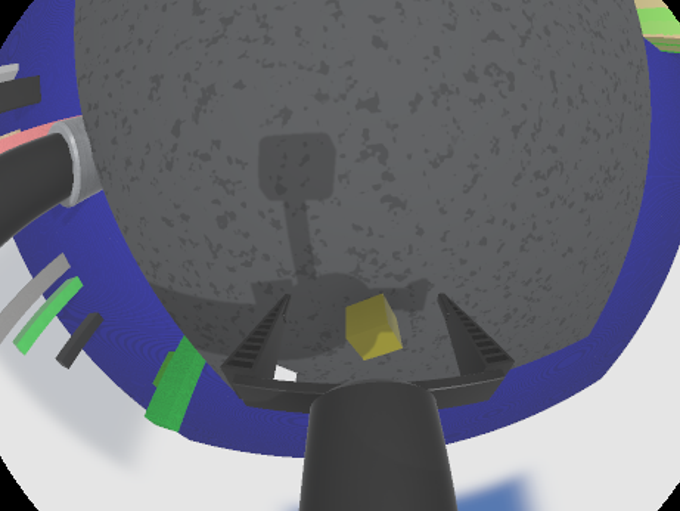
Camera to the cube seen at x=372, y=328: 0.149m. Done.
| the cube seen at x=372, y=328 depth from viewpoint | 0.149m |
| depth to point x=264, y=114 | 0.112m |
